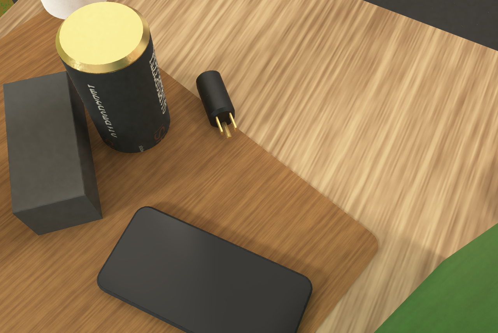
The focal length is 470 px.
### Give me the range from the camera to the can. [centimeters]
32.1 centimeters

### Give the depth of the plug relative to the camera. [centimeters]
41.3 centimeters

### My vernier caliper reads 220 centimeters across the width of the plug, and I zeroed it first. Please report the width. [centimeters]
I think there's been a mix-up: it looks like 2.4 centimeters, not 220 centimeters.

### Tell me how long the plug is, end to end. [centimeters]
6.6 centimeters

